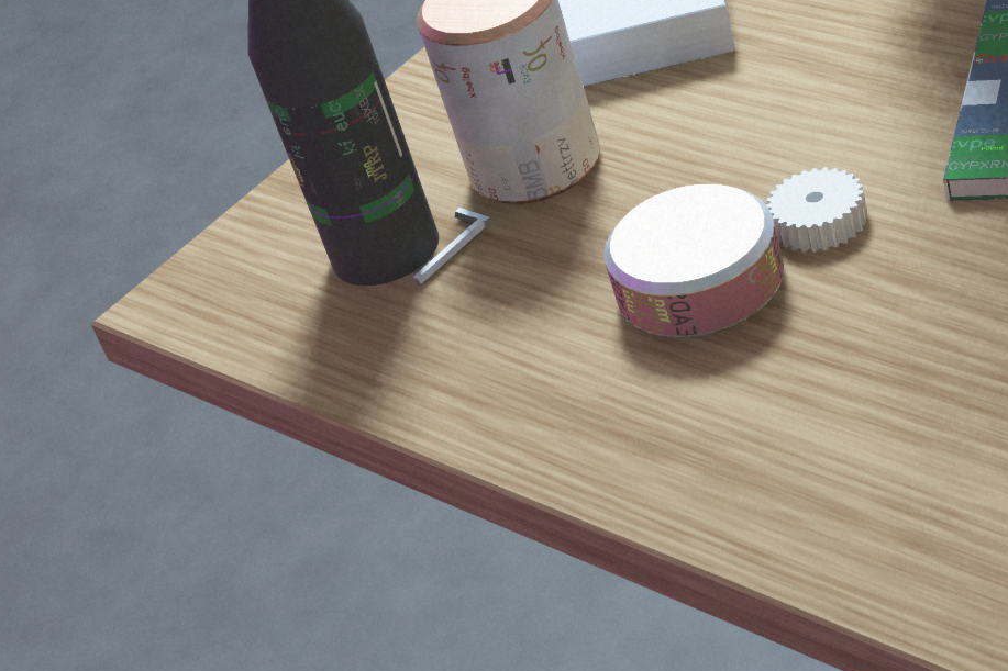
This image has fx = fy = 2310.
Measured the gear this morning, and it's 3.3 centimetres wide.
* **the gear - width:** 3.3 centimetres
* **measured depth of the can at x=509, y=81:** 85.6 centimetres
